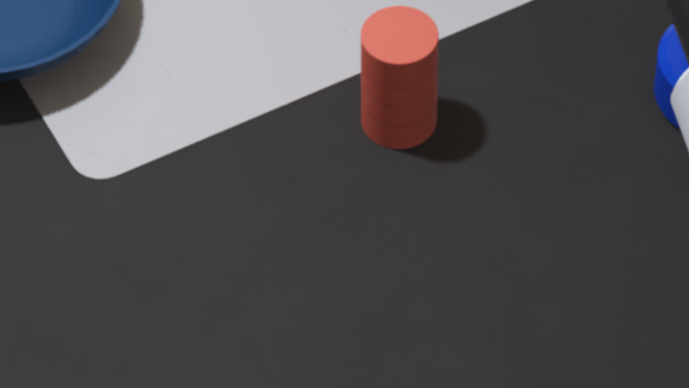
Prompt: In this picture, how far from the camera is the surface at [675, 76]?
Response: 4.6 feet.

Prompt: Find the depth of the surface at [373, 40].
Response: 4.5 feet.

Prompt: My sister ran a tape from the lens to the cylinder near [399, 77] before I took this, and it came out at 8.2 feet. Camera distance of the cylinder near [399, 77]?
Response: 8.2 feet.

